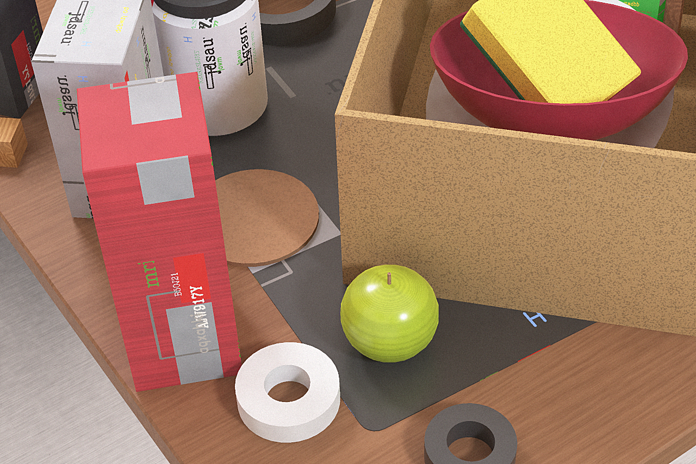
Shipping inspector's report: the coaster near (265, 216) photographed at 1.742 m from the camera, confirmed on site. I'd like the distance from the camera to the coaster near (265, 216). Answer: 1.742 m
